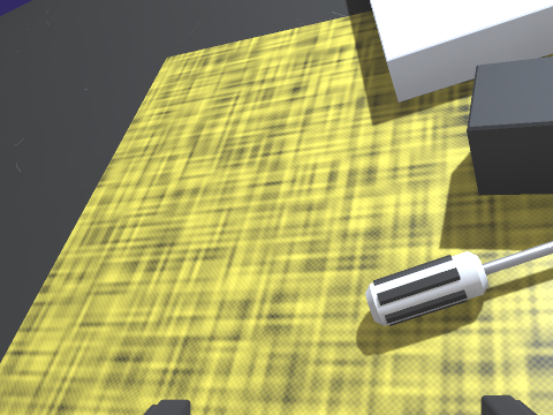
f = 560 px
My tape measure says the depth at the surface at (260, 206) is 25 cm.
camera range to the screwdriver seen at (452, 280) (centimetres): 17.3
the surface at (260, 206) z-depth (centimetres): 25
